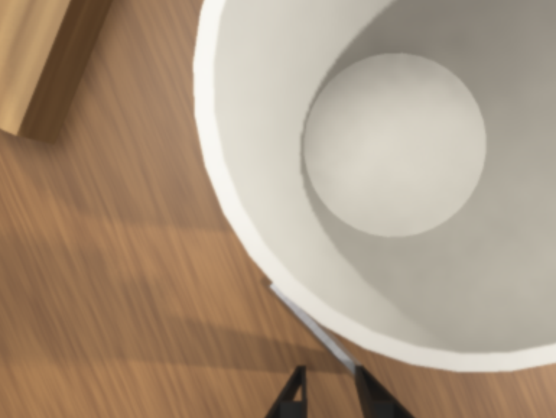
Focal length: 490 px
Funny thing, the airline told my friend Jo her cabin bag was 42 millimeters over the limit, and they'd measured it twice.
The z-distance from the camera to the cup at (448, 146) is 155 millimeters.
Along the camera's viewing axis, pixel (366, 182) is 157 millimeters out.
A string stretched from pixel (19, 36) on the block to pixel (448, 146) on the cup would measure 131 millimeters.
